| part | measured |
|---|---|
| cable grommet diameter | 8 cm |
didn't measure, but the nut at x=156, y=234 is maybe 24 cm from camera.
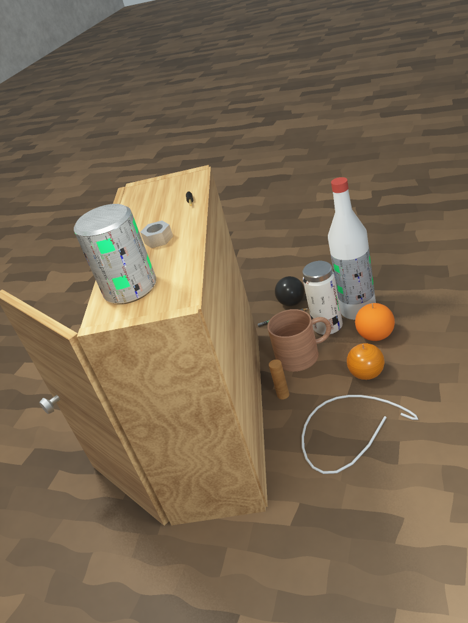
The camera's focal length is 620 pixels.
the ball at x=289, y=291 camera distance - 134 cm
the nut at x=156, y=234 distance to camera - 89 cm
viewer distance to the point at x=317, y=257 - 152 cm
